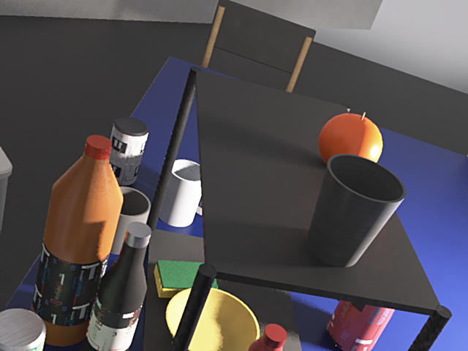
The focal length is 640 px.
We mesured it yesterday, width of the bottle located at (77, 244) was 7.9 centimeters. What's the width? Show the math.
Physical size ≈ 7.9 cm, as given
So the width is 7.9 cm.
